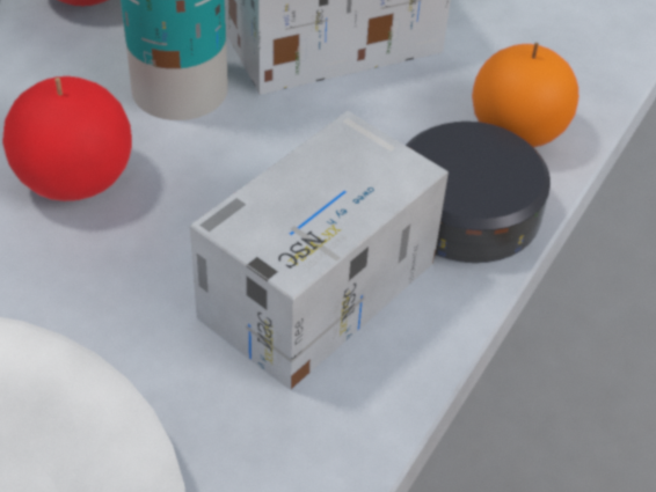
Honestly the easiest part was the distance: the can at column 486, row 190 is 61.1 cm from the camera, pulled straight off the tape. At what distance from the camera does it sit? 61.1 cm.
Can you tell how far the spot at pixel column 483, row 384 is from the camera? 161.3 cm.
